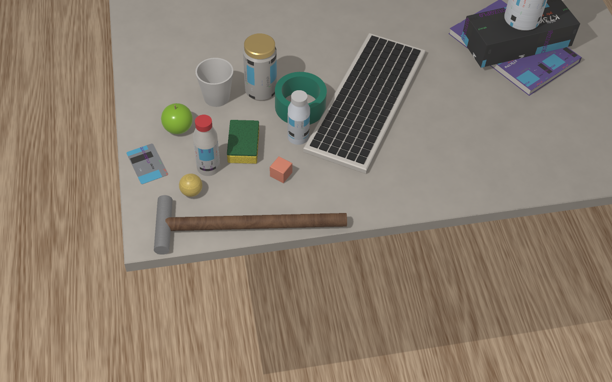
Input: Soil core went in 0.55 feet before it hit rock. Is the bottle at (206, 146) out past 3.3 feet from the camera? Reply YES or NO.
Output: YES
